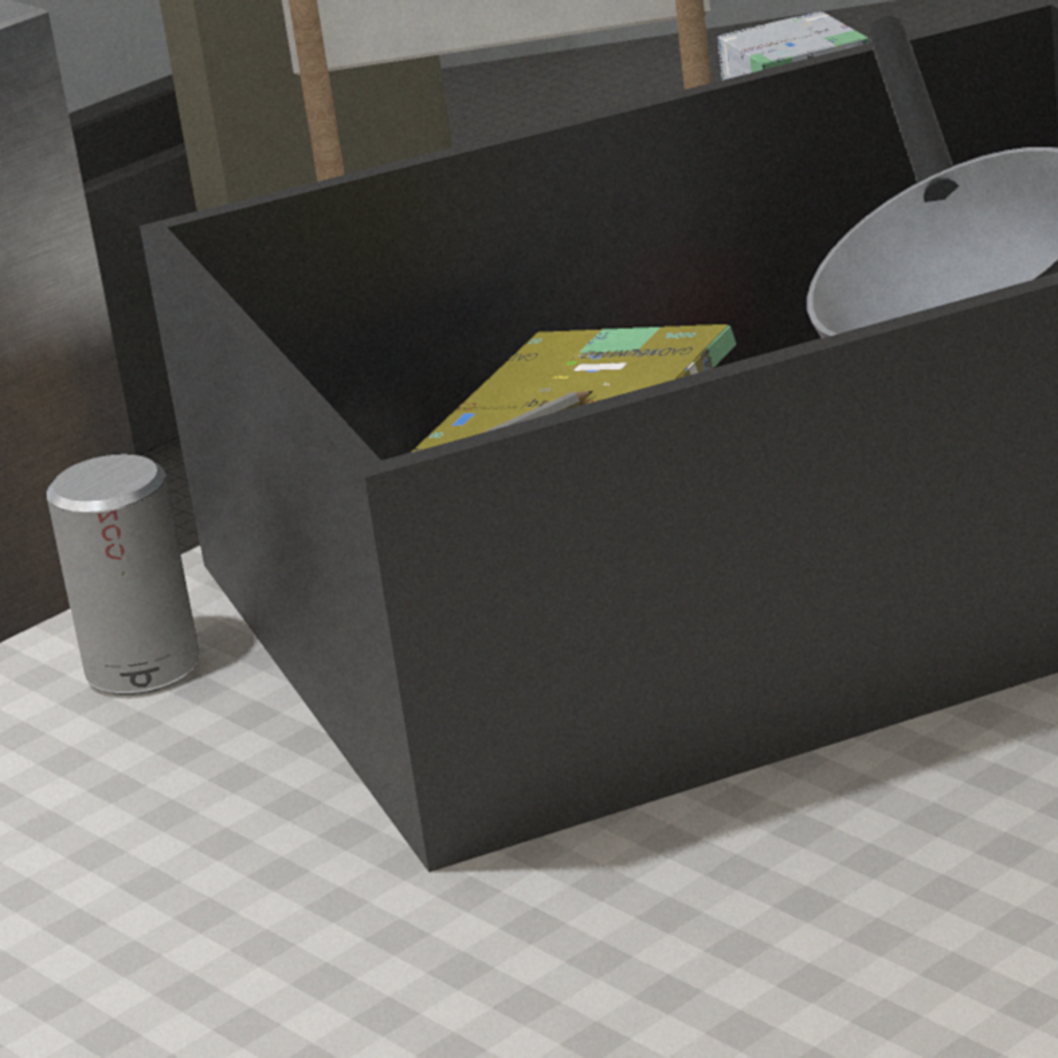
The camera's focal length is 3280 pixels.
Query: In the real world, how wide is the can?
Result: around 0.06 m
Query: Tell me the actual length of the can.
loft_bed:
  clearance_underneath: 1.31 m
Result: around 0.13 m
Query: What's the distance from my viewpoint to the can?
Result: around 1.8 m
